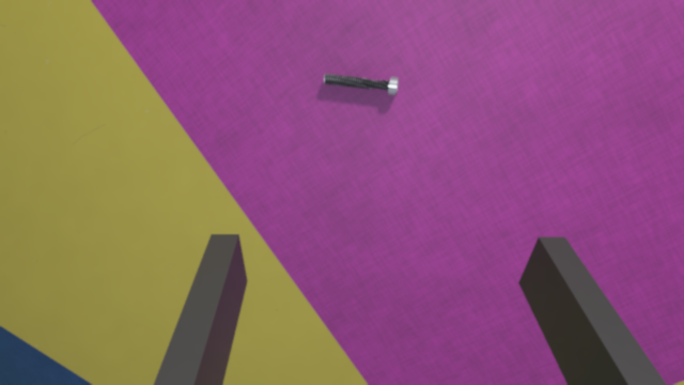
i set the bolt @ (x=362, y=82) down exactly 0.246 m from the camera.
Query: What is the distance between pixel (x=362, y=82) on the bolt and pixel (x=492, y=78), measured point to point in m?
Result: Around 0.081 m
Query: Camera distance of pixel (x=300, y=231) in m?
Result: Around 0.288 m
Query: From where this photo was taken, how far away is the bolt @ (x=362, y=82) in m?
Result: 0.246 m
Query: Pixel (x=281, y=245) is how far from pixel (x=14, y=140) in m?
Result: Around 0.223 m
